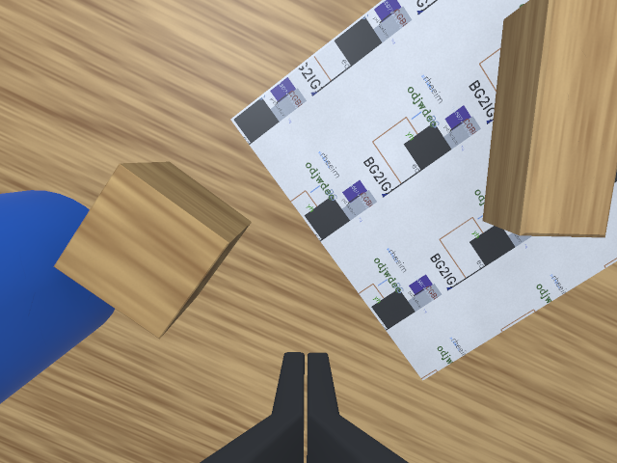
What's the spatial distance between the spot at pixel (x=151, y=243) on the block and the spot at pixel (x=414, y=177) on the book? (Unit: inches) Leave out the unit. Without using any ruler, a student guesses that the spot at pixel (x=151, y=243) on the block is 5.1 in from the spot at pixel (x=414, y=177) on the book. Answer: 4.4
